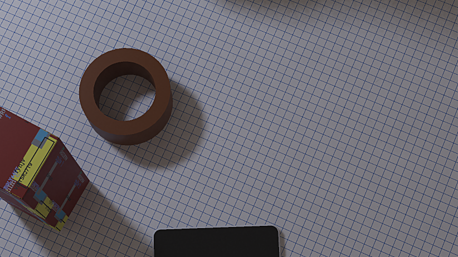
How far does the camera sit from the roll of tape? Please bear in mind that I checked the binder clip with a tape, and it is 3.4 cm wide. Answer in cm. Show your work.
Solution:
Real span ≈ 11.0 cm
Edge pixels: (86, 116), (167, 76)
Span in the image = √((167 − 86)² + (116 − 76)²) = 90 px
Focal length ≈ 870 px
Depth = focal length × real span ÷ span in the image = 870 × 11.0 ÷ 90 = 106.3 cm
